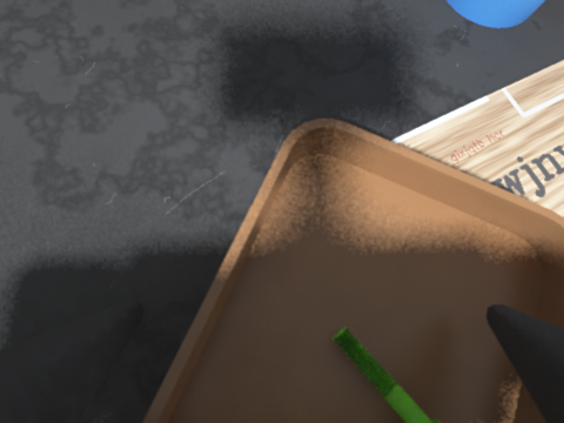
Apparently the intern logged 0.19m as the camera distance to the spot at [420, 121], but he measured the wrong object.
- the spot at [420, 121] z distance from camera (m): 0.167
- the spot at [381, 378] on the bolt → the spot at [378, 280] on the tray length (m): 0.031
